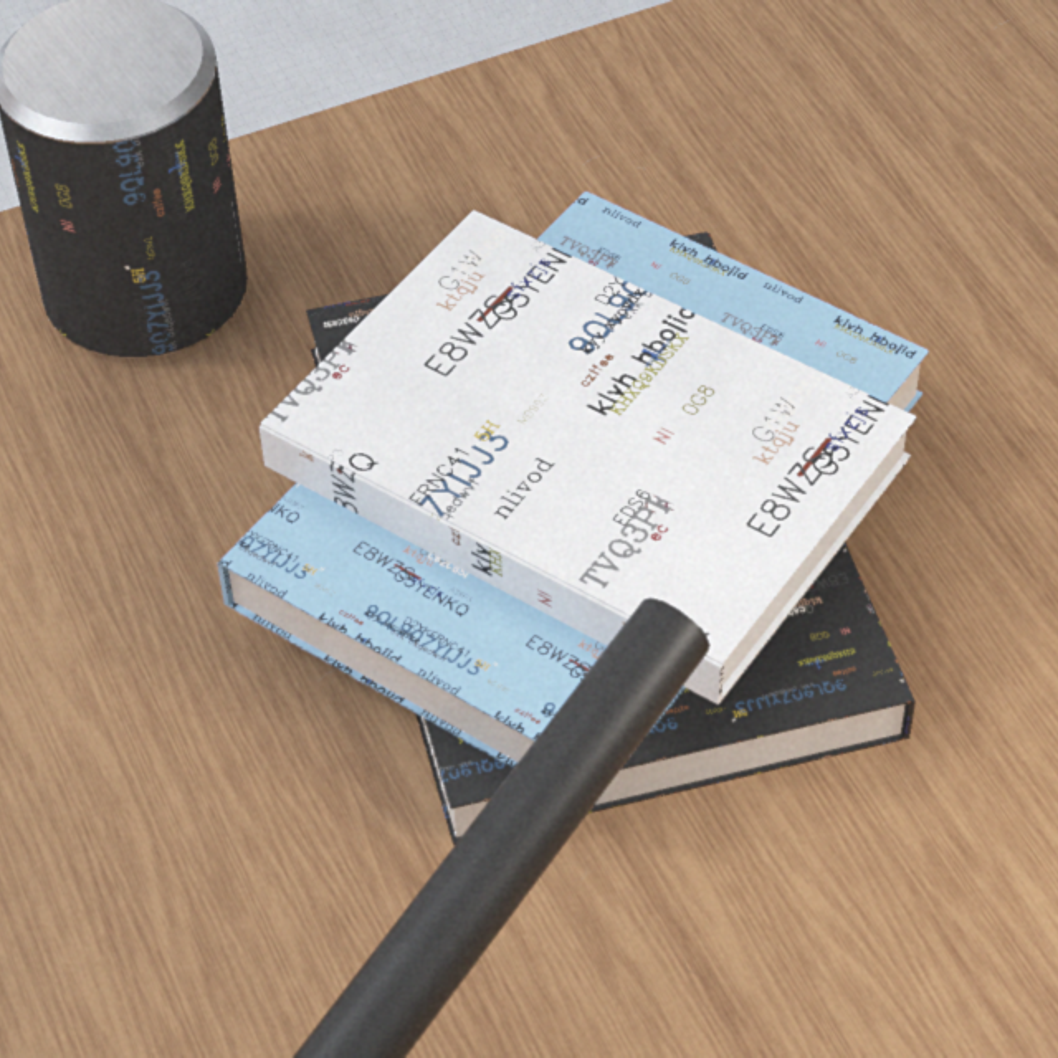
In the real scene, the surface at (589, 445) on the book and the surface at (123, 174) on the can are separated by 18.1 cm, point to point.
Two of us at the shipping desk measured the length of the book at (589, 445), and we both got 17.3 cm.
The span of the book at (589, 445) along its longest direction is 17.3 cm.
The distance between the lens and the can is 85.9 cm.
